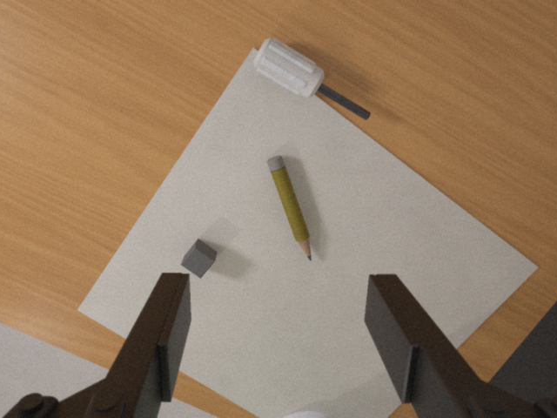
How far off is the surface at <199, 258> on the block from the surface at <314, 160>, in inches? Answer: 4.9 in
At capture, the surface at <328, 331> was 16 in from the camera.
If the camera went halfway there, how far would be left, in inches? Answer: 8 in
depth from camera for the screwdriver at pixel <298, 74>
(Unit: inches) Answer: 12.3 in
